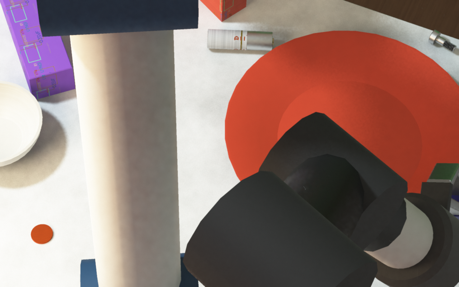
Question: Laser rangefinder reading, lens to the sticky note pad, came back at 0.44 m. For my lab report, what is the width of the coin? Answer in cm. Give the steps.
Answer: Distance from the camera ≈ 125.3 cm
Edge pixels: (31, 234), (52, 234)
Apparent span = 52 - 31 = 21 px
Focal length ≈ 1280 px
Real span = distance from the camera * apparent span / focal length = 125.3 * 21 / 1280 = 2.1 cm
